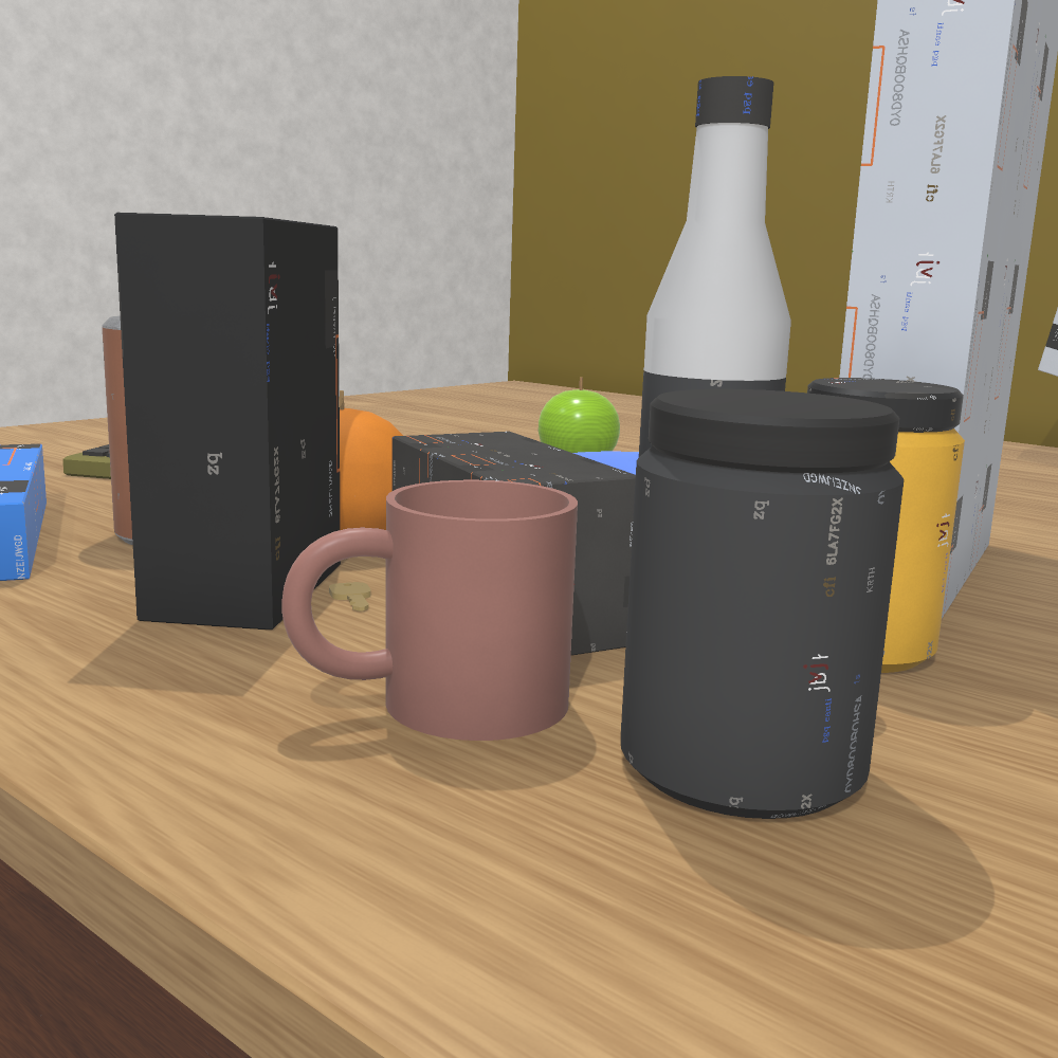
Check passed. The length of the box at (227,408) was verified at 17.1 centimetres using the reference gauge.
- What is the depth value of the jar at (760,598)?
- 30 centimetres
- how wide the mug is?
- 9.8 centimetres
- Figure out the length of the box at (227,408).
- 17.1 centimetres
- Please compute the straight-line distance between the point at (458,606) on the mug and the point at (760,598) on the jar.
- 10.4 centimetres
